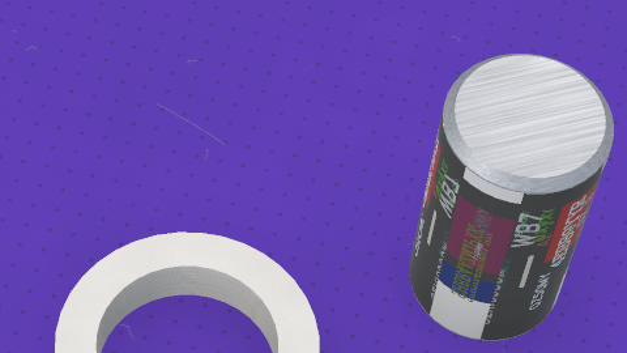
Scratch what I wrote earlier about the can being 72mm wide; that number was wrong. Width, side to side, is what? It's about 64mm across.
